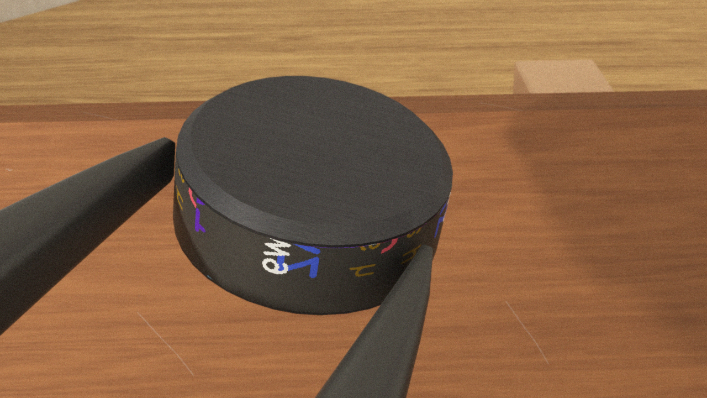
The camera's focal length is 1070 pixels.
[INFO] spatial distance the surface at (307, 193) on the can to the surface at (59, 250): 3 inches
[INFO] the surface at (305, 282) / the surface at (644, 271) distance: 11 inches
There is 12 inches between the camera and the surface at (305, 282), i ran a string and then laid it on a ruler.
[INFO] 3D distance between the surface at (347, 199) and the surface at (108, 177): 3 inches
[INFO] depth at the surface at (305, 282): 12 inches
